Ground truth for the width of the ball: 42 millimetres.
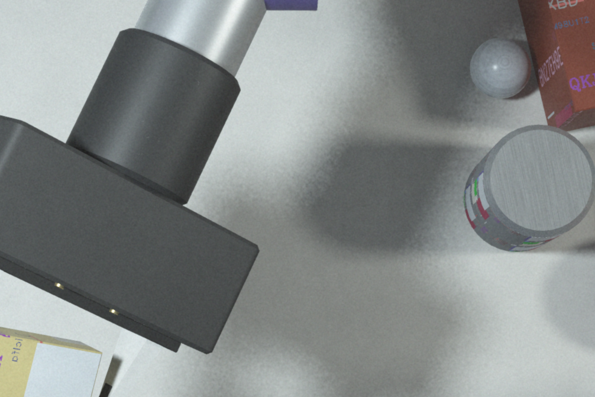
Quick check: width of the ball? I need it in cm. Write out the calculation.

True span = 4.2 cm (from the question)
There's nothing to calculate: the width is 4.2 cm.
